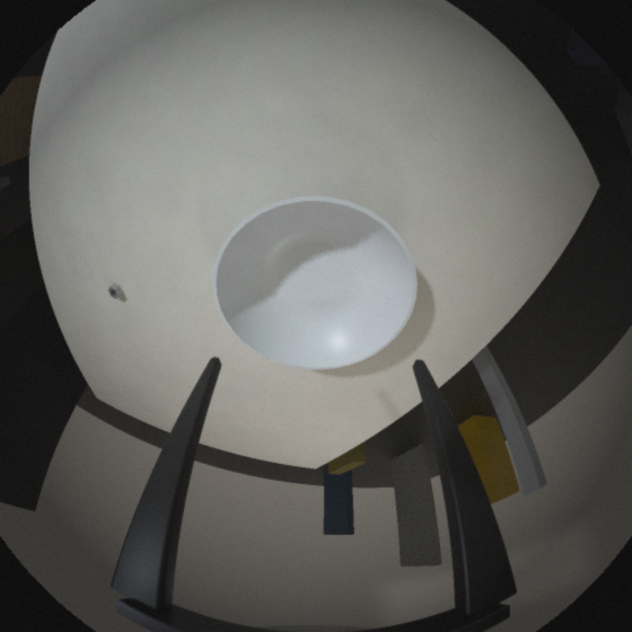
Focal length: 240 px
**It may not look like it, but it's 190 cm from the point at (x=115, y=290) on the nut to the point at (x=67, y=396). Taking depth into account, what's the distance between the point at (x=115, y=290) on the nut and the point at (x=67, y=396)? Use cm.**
190 cm

